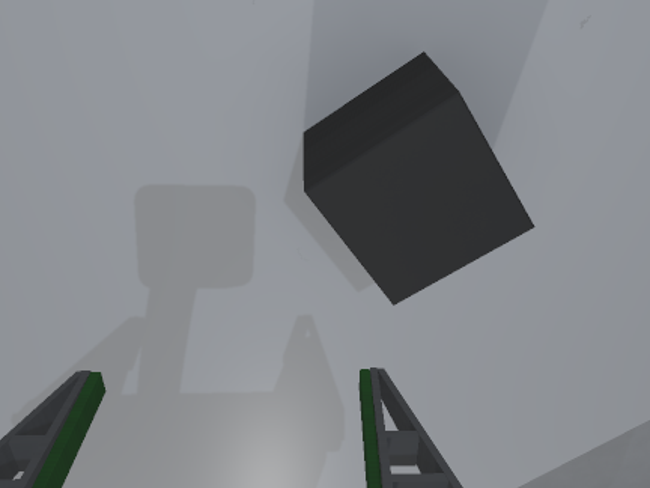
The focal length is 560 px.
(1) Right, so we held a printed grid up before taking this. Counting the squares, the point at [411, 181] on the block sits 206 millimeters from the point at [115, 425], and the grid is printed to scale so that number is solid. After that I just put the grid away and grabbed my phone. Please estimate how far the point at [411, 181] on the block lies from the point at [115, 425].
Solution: A string stretched from the point at [411, 181] on the block to the point at [115, 425] would measure 206 millimeters.
